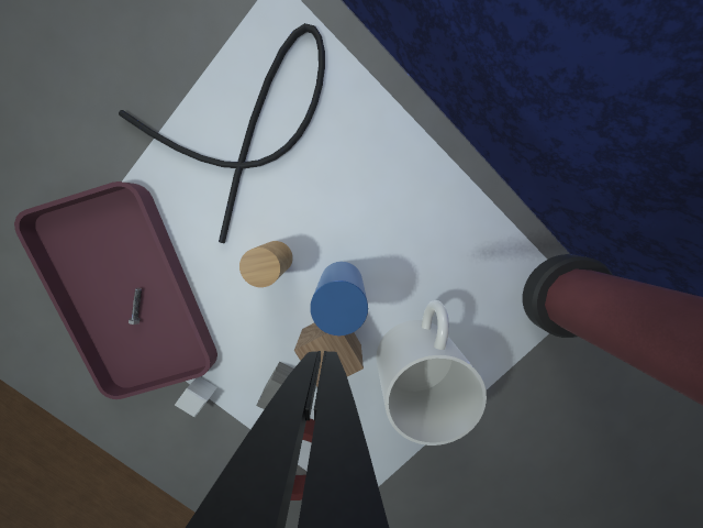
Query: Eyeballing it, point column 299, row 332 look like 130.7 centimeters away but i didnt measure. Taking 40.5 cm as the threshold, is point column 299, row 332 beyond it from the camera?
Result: no
